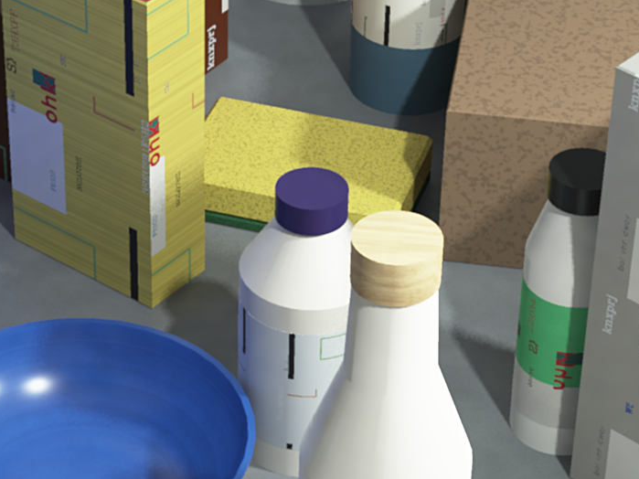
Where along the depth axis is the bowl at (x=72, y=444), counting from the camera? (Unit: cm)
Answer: 108.7 cm
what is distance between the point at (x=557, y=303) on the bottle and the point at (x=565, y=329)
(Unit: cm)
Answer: 1.3 cm
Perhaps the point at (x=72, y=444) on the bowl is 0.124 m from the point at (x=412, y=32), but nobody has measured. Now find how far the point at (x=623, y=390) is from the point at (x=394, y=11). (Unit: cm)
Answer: 30.4 cm
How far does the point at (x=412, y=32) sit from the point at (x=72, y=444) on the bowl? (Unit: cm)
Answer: 31 cm
